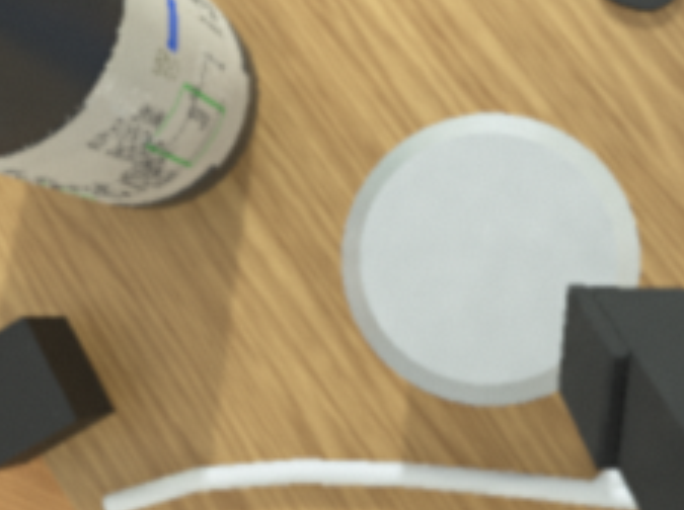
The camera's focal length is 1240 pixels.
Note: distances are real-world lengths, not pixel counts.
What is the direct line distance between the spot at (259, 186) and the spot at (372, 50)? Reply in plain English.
Straight-line distance, the spot at (259, 186) to the spot at (372, 50): 2 inches.
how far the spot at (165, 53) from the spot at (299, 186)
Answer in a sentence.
The spot at (165, 53) and the spot at (299, 186) are 3.8 inches apart.
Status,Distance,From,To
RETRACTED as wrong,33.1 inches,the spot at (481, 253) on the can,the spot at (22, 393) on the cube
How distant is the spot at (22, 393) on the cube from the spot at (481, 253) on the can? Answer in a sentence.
The straight-line distance between the spot at (481, 253) on the can and the spot at (22, 393) on the cube is 6.7 inches.
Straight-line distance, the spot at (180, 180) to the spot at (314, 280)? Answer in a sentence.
The distance from the spot at (180, 180) to the spot at (314, 280) is 2 inches.
